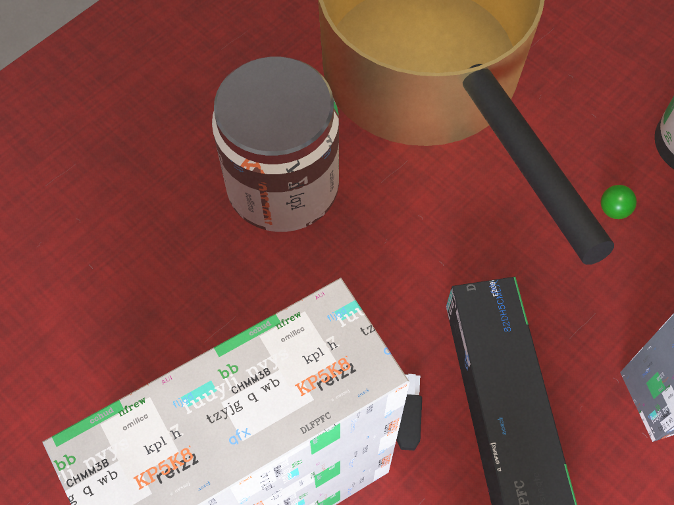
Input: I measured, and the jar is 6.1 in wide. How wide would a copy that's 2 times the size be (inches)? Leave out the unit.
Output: 12.2
